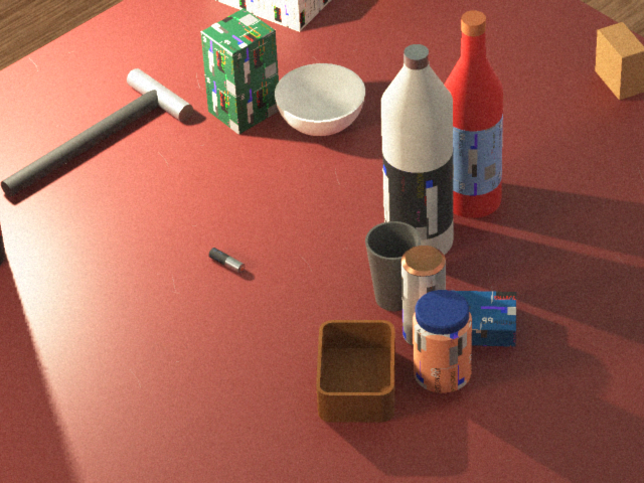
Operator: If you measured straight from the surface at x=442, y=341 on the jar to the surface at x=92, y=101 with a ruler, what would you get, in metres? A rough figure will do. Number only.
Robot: 0.7
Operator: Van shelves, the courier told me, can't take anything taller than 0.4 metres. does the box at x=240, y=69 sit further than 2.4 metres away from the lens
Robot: Yep
